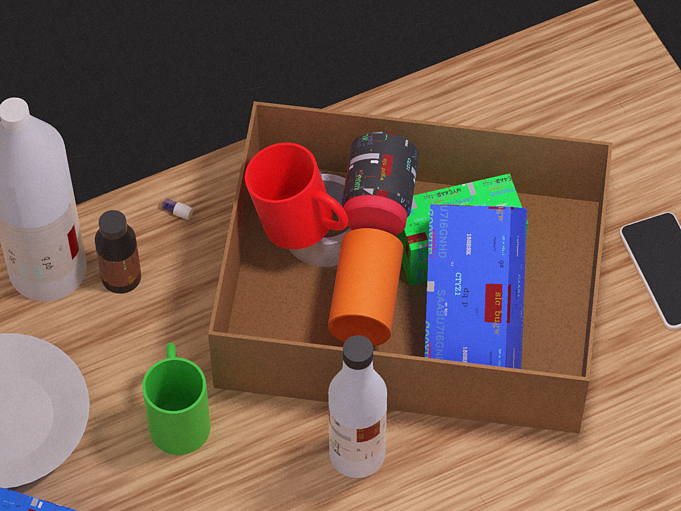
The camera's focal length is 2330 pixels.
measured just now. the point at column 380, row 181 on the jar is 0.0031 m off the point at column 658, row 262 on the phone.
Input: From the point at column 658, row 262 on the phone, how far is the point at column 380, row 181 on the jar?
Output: I think there's been a mix-up: it looks like 0.3 m, not 0.0031 m.
